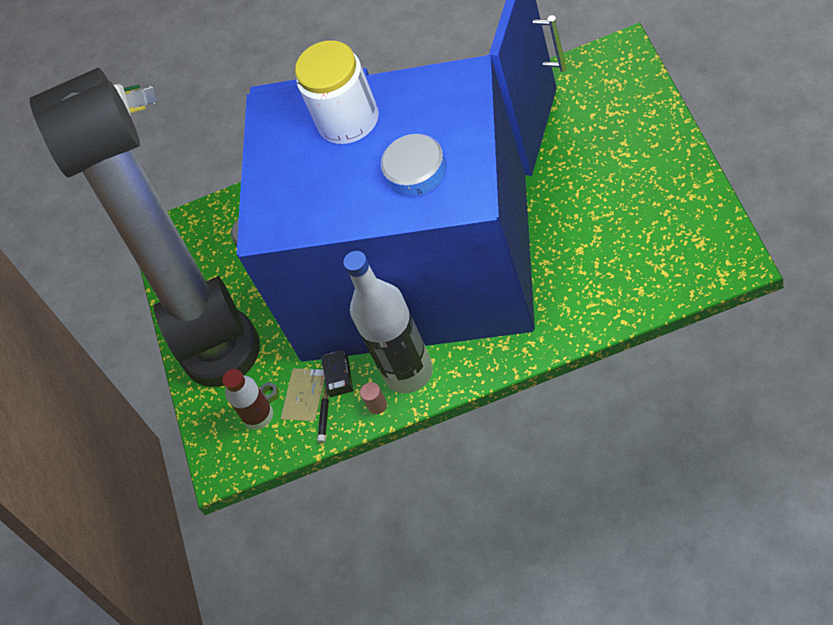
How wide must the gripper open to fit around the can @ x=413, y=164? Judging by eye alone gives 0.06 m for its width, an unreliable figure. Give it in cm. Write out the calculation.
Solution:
Depth ≈ 199.5 cm
Edge pixels: (384, 174), (443, 155)
Size in pixels = √((443 - 384)² + (174 - 155)²) = 62 px
Focal length ≈ 1500 px
True size = depth × size in pixels / focal length = 199.5 × 62 / 1500 = 8.2 cm
